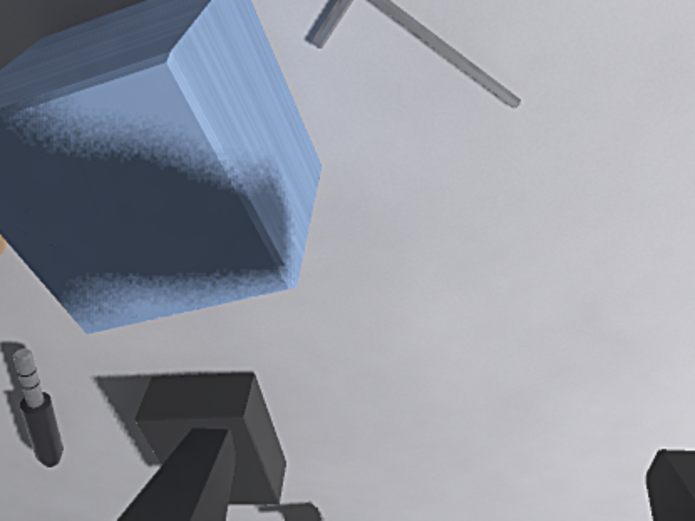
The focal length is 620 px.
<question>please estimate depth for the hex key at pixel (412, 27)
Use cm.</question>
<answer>15.3</answer>
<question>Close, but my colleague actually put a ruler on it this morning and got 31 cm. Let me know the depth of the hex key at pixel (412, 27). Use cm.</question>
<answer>31</answer>
